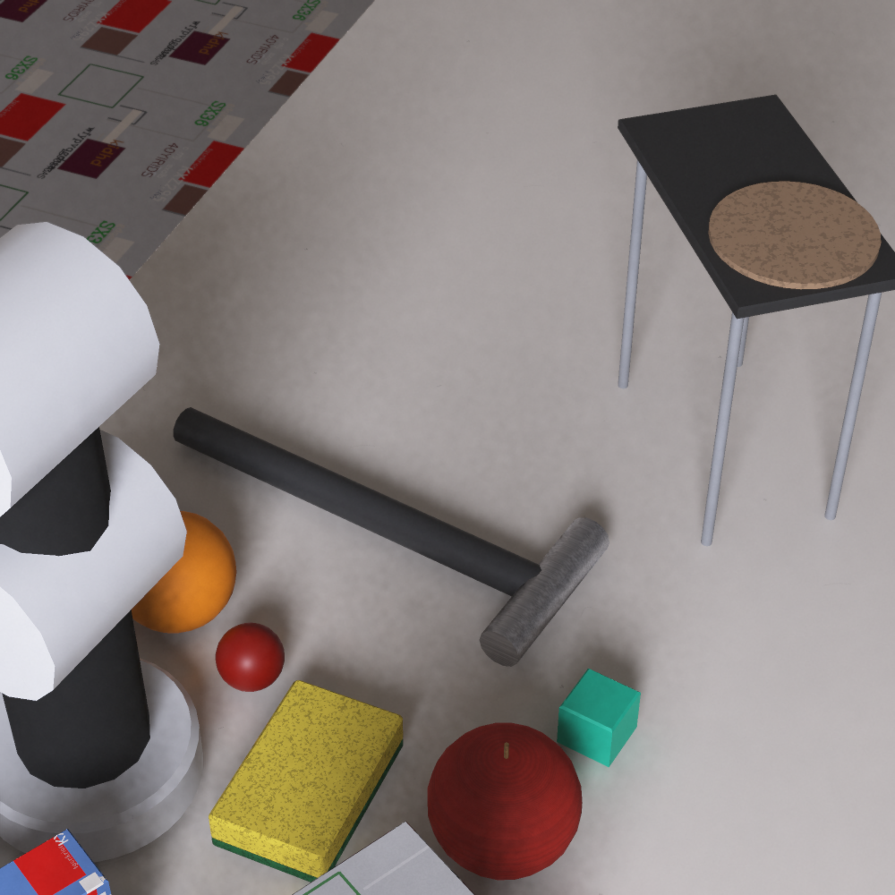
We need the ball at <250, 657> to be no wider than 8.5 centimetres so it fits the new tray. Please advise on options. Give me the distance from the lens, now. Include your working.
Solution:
Actual size ≈ 3.9 cm
Endpoints: (216, 657), (284, 657)
Size in pixels = 284 - 216 = 68 px
Focal length ≈ 1860 px
Depth = focal length * actual size / size in pixels = 1860 * 3.9 / 68 = 106.7 cm
